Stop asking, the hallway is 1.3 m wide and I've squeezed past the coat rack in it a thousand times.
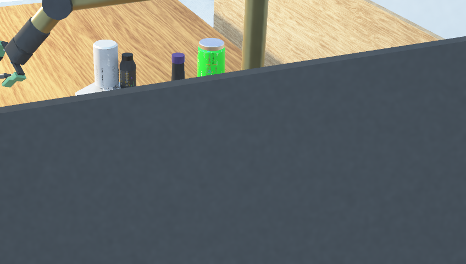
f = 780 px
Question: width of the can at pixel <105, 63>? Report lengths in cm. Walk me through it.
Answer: Depth ≈ 211.2 cm
Endpoints: (94, 64), (118, 63)
Size in pixels = √((118 − 94)² + (64 − 63)²) = 24 px
Real size = depth × size in pixels / focal length = 211.2 × 24 / 780 = 6.5 cm
